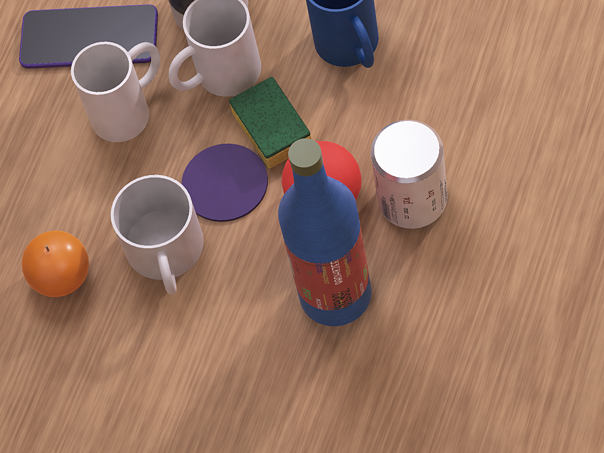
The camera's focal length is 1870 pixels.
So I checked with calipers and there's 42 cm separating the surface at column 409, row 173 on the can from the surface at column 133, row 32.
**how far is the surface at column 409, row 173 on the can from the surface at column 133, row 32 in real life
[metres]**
0.42 m

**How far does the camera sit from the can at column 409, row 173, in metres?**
~1.9 m

